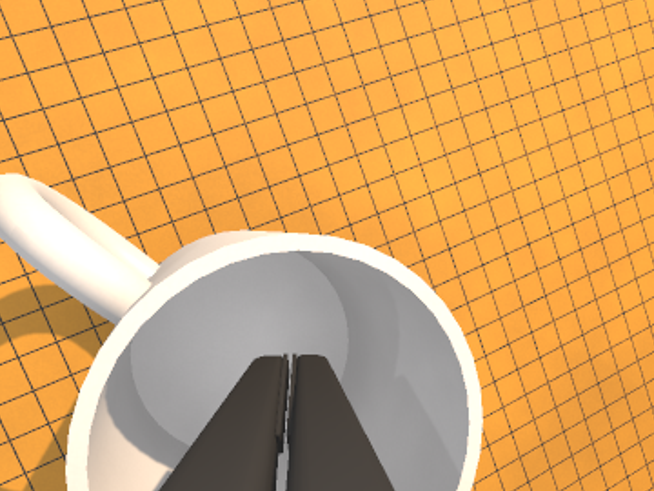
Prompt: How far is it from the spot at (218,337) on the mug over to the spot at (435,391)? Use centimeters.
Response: around 7.7 cm

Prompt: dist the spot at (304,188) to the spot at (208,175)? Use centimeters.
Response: around 3.1 cm

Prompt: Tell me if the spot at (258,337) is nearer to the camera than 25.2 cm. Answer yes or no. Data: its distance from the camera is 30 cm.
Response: no

